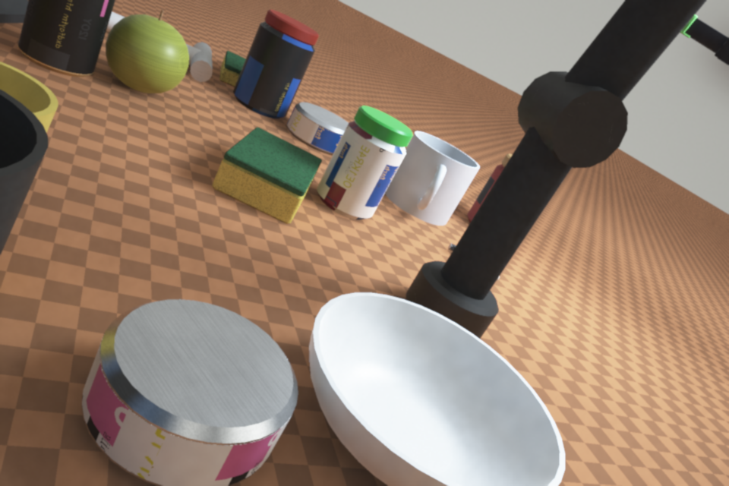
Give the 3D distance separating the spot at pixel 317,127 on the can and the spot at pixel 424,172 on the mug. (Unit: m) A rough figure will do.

Around 0.15 m

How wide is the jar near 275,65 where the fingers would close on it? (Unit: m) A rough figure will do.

Around 0.07 m

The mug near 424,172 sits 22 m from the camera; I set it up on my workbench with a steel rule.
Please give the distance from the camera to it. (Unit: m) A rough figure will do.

22 m can't be right. It looks like about 0.65 m.

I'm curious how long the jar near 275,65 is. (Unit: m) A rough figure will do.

Around 0.12 m

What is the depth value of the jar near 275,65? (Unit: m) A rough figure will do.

Around 0.7 m

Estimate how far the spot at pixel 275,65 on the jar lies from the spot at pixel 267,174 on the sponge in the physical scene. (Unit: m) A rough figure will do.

Around 0.29 m

